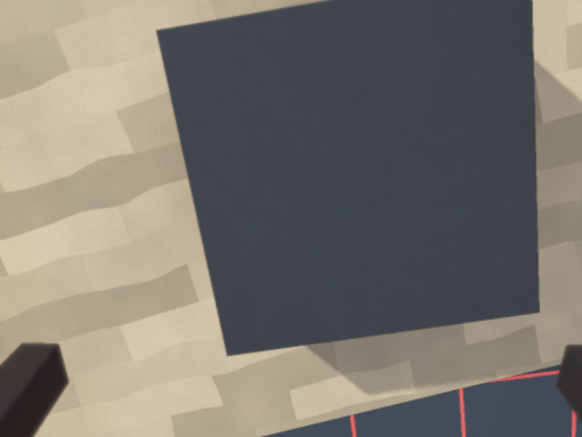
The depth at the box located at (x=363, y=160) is 5.5 inches.
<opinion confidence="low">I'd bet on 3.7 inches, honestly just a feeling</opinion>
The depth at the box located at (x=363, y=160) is 5.5 inches.
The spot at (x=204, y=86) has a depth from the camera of 5.4 inches.
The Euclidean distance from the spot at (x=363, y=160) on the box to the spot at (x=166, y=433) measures 6.3 inches.
